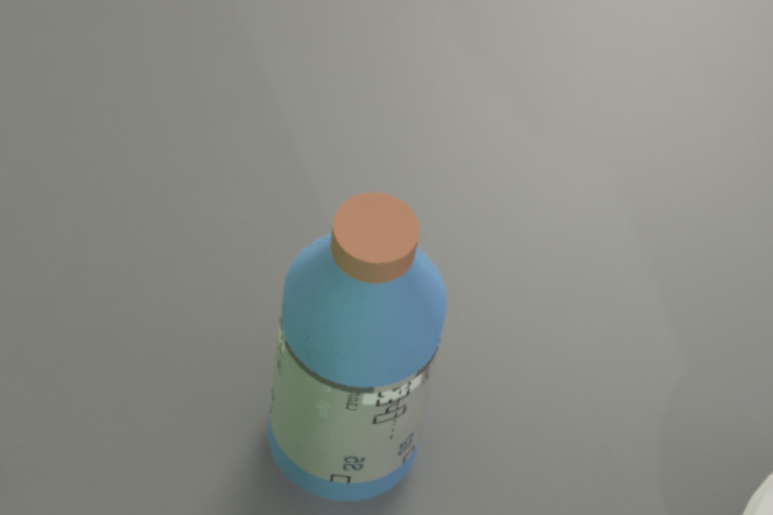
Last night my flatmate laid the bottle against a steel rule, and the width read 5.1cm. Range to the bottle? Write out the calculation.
Actual size: about 5.1 cm (as stated)
Edge pixels: (279, 336), (436, 356)
Size in the image = sqrt((436 - 279)^2 + (356 - 336)^2) = 158 px
Focal length: about 2470 px
Depth = focal length * actual size / size in the image = 2470 * 5.1 / 158 = 79.7 cm
